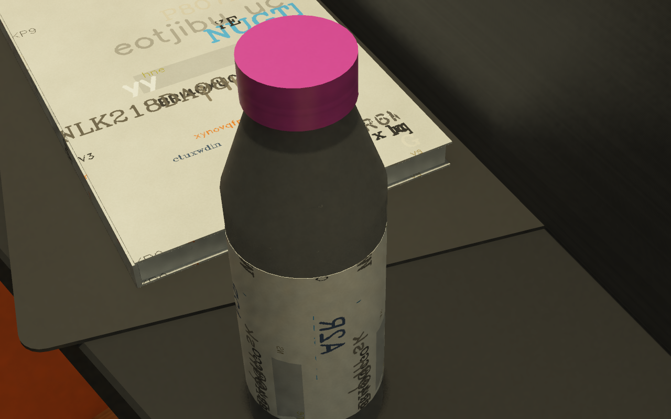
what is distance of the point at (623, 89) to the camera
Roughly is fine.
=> That's 0.32m.
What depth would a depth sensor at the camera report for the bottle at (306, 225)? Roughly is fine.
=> It's 0.25m away.
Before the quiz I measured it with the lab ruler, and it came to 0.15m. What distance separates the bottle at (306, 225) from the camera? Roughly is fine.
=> It's 0.15m.
